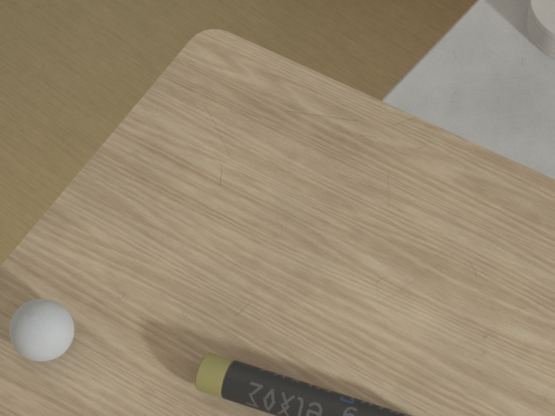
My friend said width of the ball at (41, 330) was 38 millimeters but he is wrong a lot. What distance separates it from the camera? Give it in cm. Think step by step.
True size ~ 2.7 cm
Opposite edges: (9, 330), (74, 330)
Size in pixels = 74 - 9 = 65 px
Focal length ~ 1100 px
Distance = focal length * true size / size in pixels = 1100 * 2.7 / 65 = 45.7 cm
